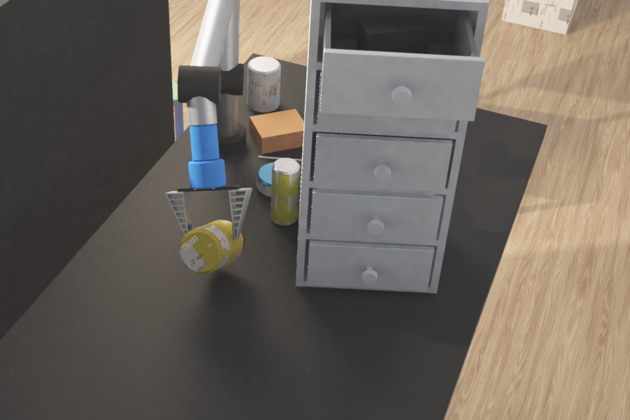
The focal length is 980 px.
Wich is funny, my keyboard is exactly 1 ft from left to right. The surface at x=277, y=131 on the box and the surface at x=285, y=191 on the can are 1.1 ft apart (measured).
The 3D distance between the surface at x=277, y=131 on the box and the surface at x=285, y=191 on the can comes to 1.1 ft.
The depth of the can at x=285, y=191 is 7.5 ft.
